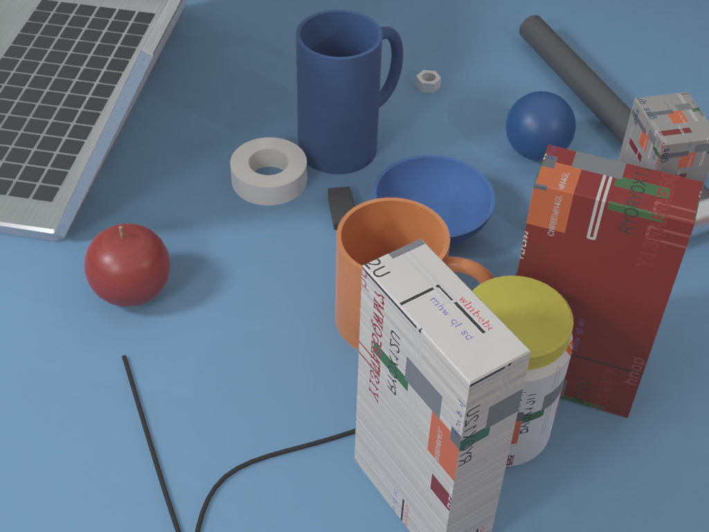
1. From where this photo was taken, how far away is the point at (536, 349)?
61.6 centimeters
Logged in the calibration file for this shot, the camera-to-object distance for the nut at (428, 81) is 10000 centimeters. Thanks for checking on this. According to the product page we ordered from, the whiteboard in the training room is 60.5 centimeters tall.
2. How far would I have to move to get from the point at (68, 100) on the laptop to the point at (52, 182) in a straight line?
10.5 centimeters
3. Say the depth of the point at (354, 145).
86.8 centimeters
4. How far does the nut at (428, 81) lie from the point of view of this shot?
I think there's been a mix-up: it looks like 95.9 centimeters, not 10000 centimeters.
